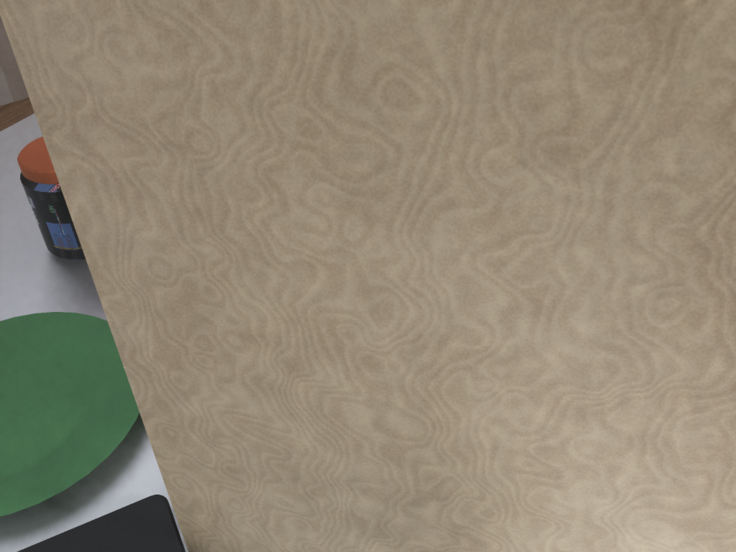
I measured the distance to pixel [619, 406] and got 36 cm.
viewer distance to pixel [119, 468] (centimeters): 69.7
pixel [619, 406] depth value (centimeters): 36
